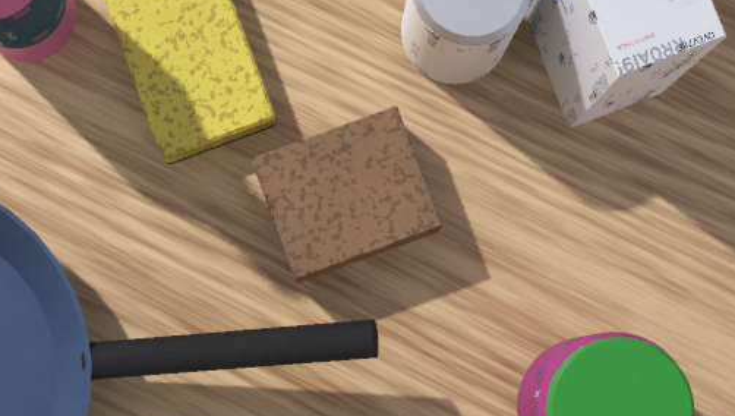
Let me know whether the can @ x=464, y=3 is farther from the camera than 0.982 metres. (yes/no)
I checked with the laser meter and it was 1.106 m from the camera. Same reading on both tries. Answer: Yes.
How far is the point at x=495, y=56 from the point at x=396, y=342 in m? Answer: 0.231 metres
